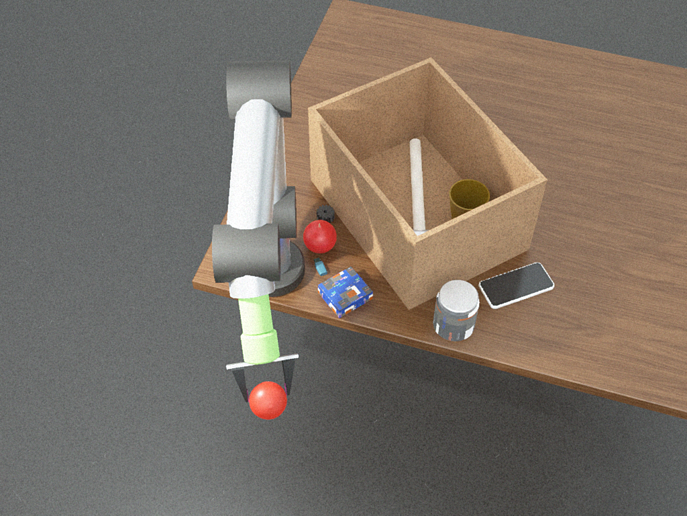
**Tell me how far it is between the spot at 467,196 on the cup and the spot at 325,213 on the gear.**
1 foot

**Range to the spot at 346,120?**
6.6 feet

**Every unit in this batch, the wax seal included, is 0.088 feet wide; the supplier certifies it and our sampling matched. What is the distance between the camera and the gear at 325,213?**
6.6 feet

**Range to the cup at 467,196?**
6.6 feet

